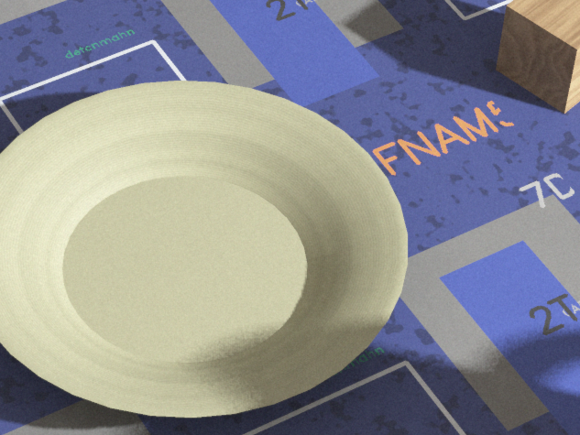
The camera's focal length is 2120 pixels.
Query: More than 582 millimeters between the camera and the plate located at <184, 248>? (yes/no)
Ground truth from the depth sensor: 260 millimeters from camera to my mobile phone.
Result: yes
